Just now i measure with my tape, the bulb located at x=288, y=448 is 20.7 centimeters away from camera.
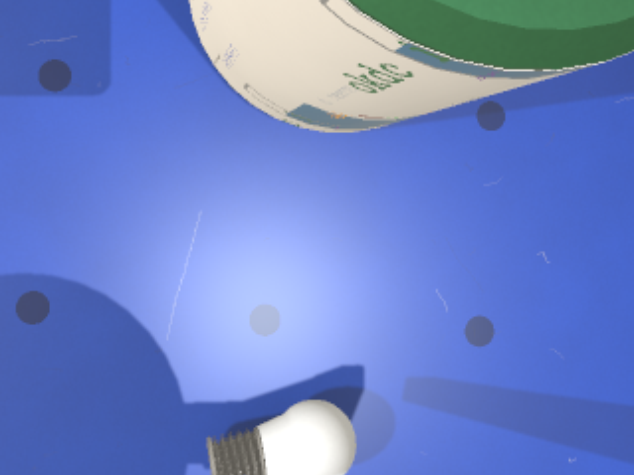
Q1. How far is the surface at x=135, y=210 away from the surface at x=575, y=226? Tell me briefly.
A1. 12.7 centimeters

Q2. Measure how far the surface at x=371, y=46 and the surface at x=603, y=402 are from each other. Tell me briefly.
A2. I get 16.7 centimeters.

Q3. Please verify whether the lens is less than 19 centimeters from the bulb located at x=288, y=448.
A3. no

